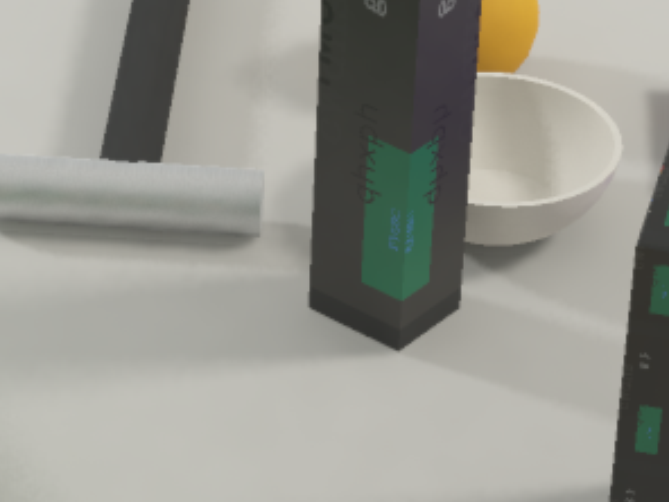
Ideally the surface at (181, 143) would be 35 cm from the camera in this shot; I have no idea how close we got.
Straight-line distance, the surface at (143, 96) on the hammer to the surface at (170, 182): 6 cm.
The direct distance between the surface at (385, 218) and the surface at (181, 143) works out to 17 cm.
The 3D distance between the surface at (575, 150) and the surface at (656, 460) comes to 37 cm.
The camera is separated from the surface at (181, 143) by 143 cm.
